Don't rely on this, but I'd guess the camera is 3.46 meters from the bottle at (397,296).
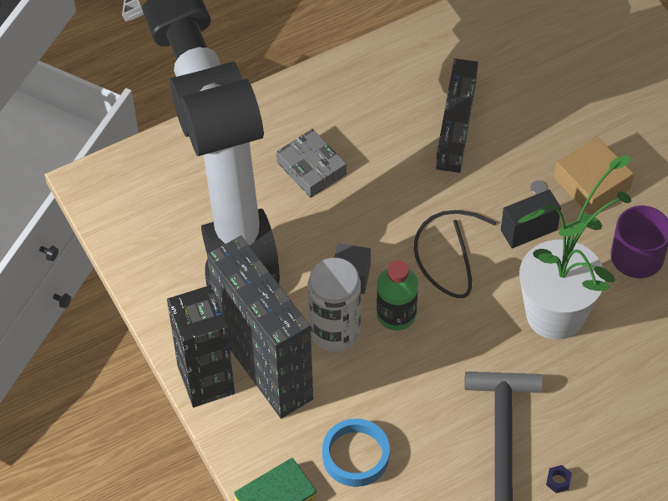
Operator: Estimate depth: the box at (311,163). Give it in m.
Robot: Depth: 2.96 meters.
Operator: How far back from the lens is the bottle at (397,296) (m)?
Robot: Roughly 2.76 meters from the viewpoint.
